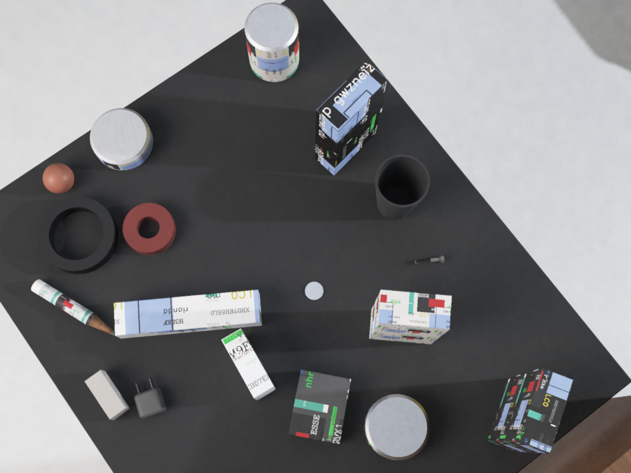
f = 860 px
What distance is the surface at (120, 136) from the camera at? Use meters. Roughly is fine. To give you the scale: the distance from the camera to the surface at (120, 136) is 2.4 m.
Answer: 2.4
